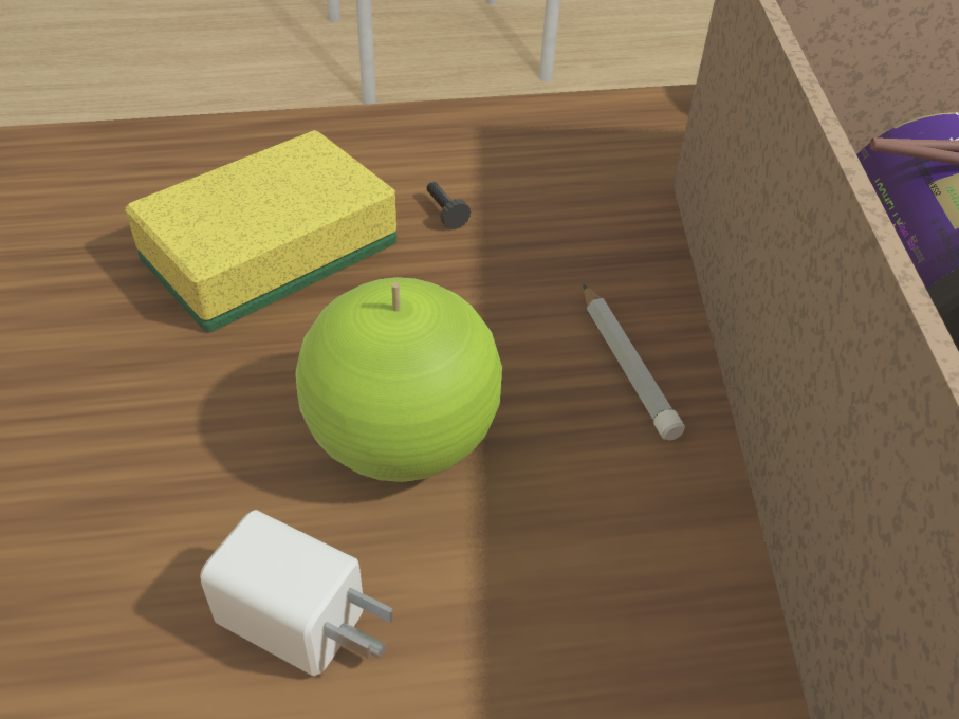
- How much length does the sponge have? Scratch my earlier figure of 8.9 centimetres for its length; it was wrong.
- About 10.5 centimetres
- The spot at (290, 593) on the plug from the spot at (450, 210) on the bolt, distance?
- About 21.8 centimetres
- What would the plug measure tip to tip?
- About 5.8 centimetres
